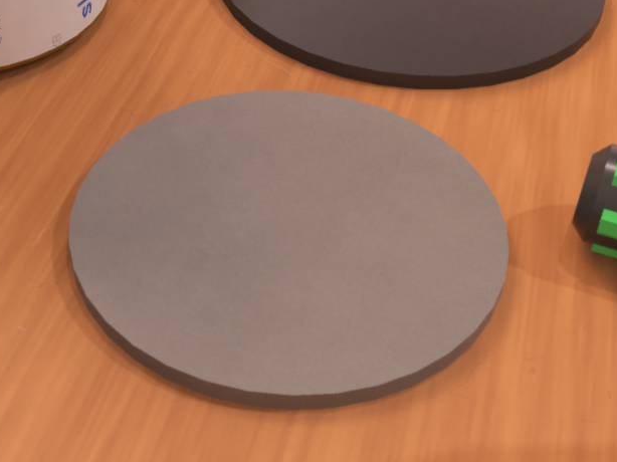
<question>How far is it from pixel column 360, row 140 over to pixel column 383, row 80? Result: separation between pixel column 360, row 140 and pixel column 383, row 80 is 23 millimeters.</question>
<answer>23 millimeters.</answer>
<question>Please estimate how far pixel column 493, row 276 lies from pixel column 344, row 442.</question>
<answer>40 millimeters.</answer>
